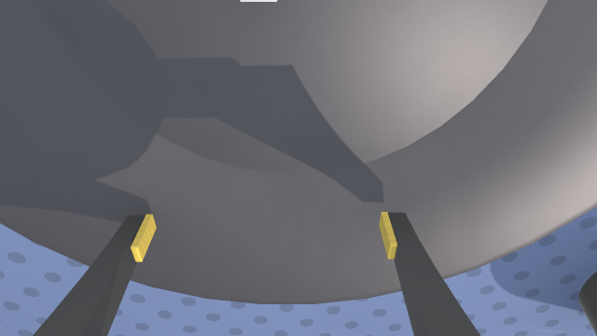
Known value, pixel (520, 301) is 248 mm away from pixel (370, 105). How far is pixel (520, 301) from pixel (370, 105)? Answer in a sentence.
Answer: Taking depth into account, pixel (520, 301) and pixel (370, 105) are 248 mm apart.
